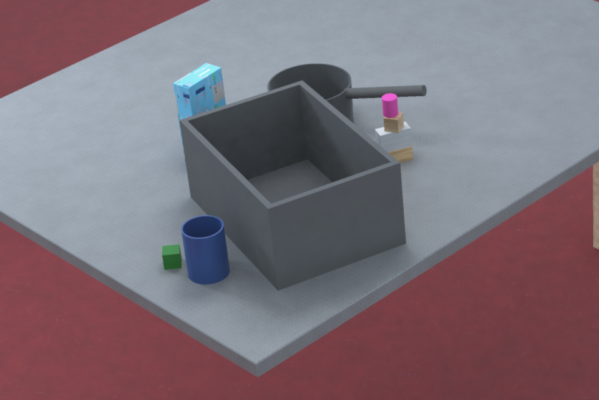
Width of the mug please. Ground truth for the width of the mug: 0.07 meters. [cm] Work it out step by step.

Actual span = 7.0 cm (your figure)
There's nothing to calculate: the width is 7.0 cm.
